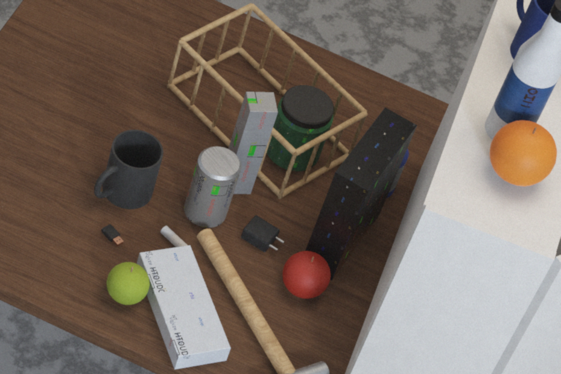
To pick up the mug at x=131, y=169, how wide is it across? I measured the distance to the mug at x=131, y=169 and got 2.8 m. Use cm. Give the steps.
Distance ~ 280.0 cm (given)
Endpoints: (108, 159), (156, 179)
Apparent span = sqrt((156 - 108)**2 + (179 - 159)**2) = 52 px
Focal length ~ 1900 px
Actual span = distance * apparent span / focal length = 280.0 * 52 / 1900 = 7.7 cm
